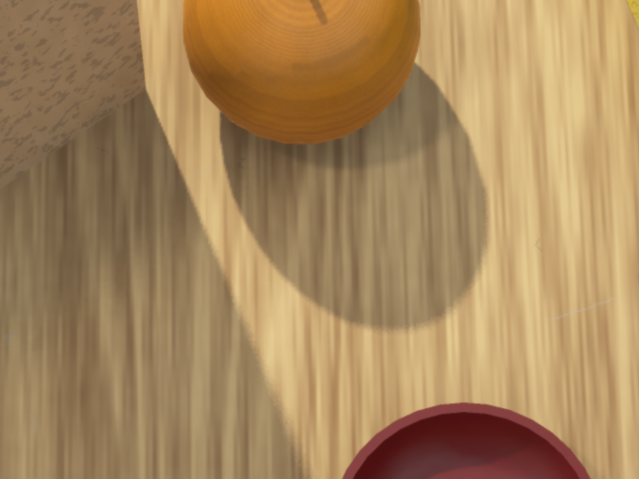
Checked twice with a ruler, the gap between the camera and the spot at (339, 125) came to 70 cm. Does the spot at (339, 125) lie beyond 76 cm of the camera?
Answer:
No.
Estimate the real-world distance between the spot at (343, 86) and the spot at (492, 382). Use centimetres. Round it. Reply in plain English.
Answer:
Measured point to point, the spot at (343, 86) and the spot at (492, 382) are 9 cm apart.
